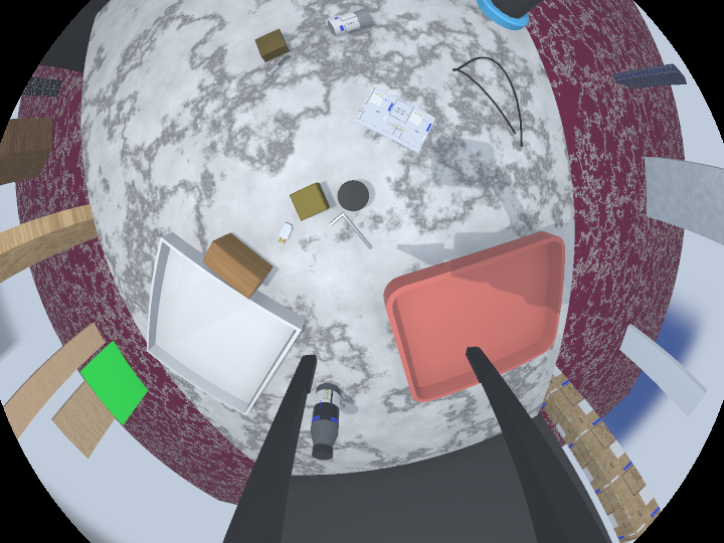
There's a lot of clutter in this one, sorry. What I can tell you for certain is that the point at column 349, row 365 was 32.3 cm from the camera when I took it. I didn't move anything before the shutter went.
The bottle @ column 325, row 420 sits 26.8 cm from the camera.
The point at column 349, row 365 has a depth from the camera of 32.3 cm.
